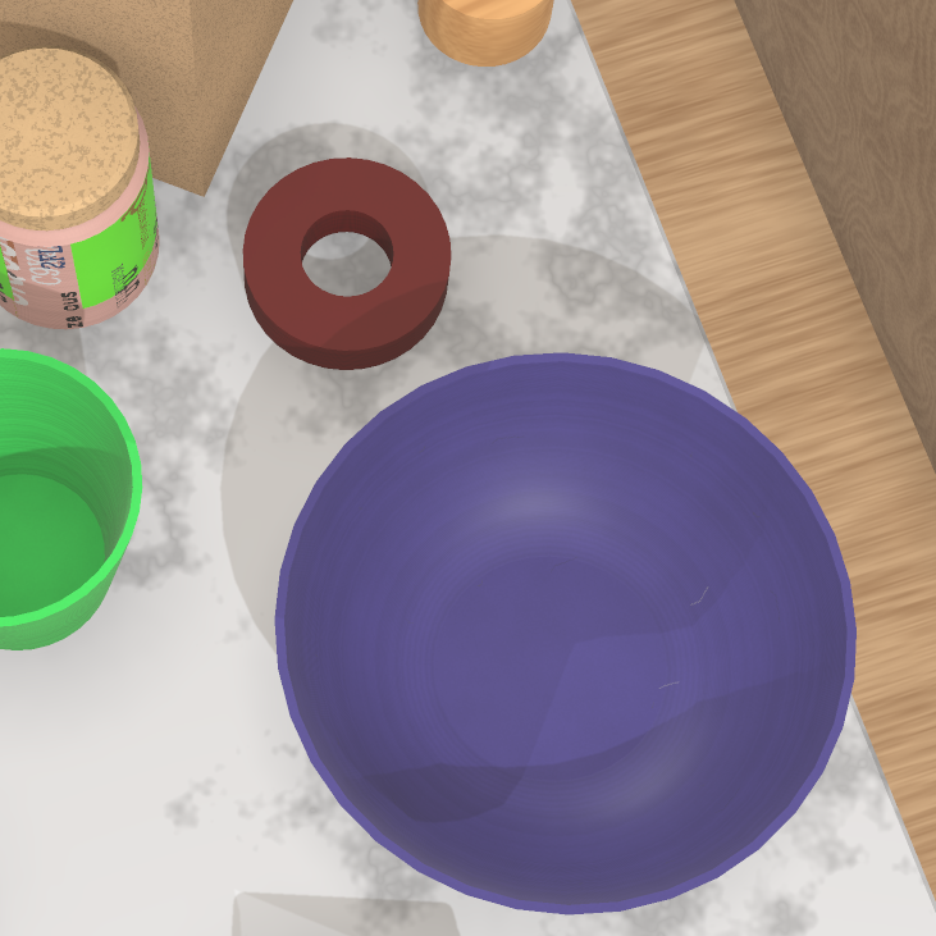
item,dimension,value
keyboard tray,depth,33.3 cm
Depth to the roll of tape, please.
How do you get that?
Actual size ≈ 7.1 cm
Edges: (243, 263), (450, 263)
Size in pixels = 450 − 243 = 207 px
Focal length ≈ 2790 px
Distance from the camera = focal length × actual size ÷ size in pixels = 2790 × 7.1 ÷ 207 = 95.7 cm
